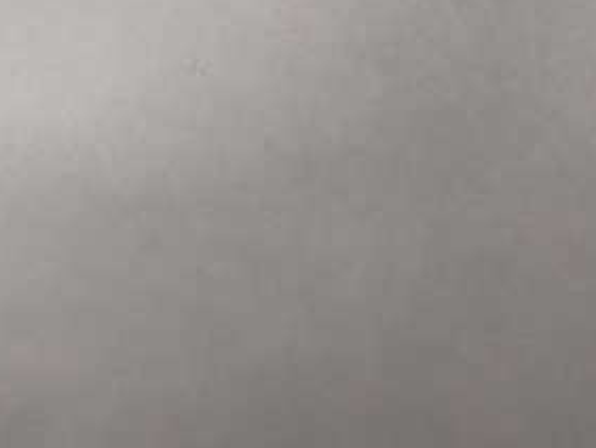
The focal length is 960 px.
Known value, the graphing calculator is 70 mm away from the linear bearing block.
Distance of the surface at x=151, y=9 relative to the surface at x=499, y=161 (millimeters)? 34
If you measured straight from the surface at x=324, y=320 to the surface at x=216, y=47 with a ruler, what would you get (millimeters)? 31
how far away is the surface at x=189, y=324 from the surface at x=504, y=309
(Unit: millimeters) 32
